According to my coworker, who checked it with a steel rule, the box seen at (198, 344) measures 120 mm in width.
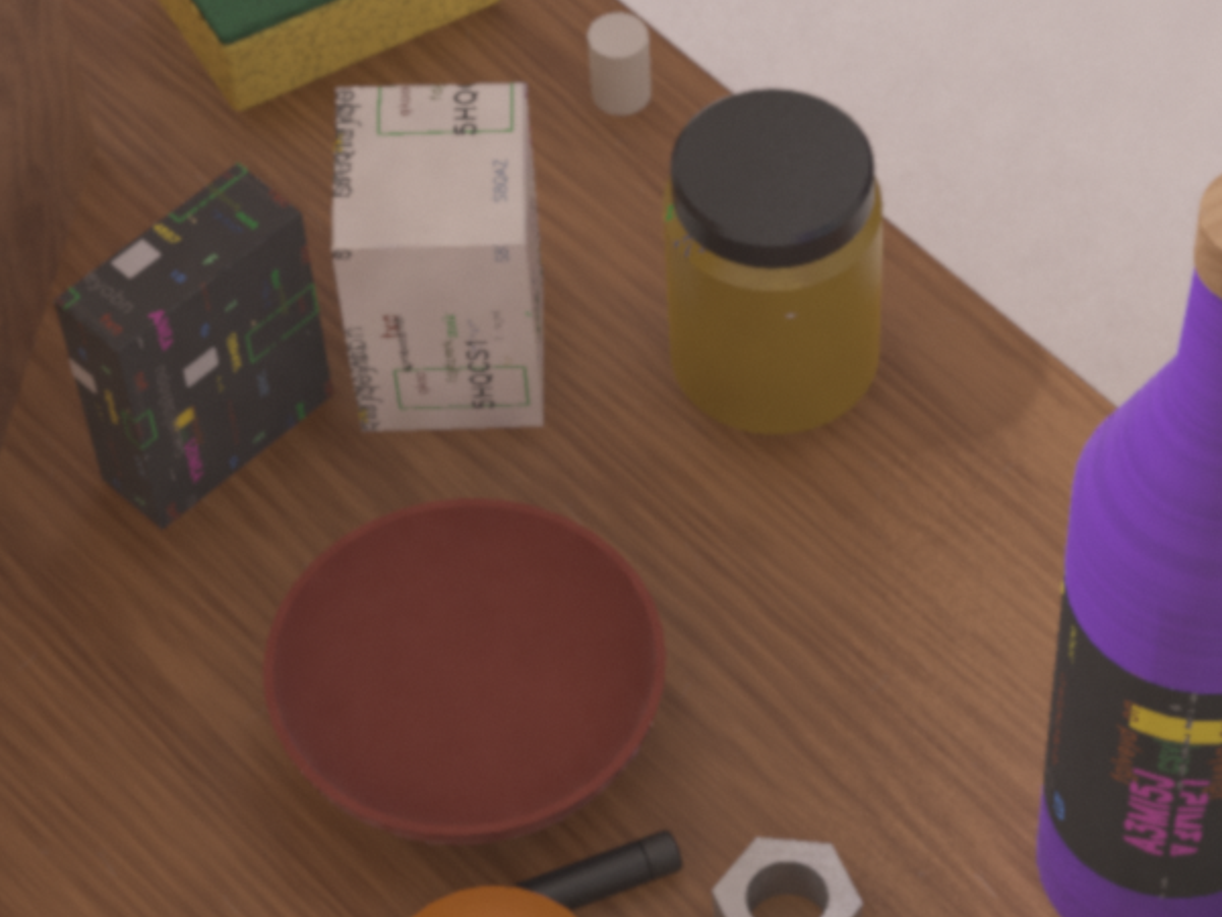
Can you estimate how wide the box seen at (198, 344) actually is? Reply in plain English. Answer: The span of the box seen at (198, 344) from edge to edge is 120 mm.
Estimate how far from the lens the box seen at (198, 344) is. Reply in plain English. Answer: Seen from the camera, the box seen at (198, 344) lies at a depth of 1618 mm.
